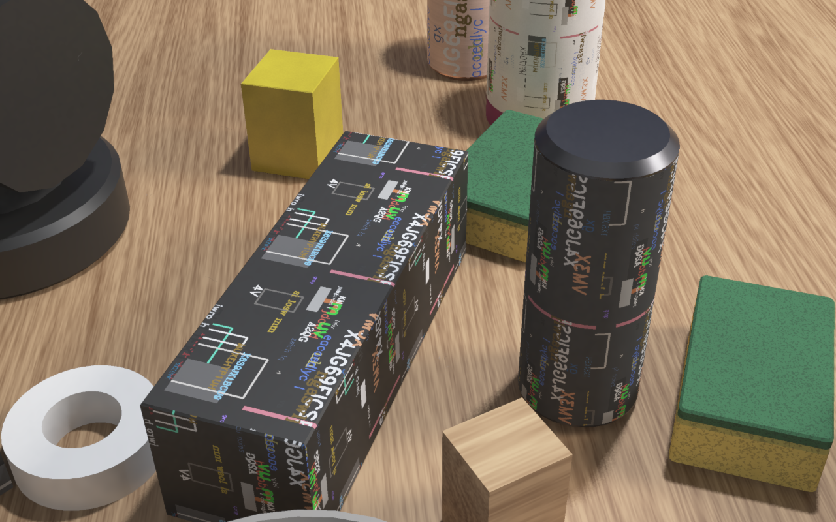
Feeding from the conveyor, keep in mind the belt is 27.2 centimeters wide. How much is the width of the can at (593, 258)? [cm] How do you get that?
Depth ≈ 40.4 cm
Opposite edges: (527, 252), (657, 274)
Apparent size = √((657 - 527)² + (274 - 252)²) = 132 px
Focal length ≈ 1040 px
Actual size = depth · apparent size / focal length = 40.4 · 132 / 1040 = 5.1 cm
